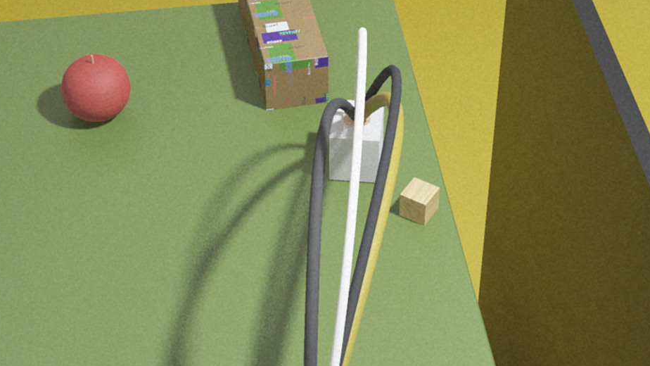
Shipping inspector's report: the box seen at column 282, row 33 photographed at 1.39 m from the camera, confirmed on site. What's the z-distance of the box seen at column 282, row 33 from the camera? 1.39 m.
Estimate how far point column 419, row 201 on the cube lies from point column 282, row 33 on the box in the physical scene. 0.22 m.
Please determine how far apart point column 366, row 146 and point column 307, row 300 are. 0.32 m.
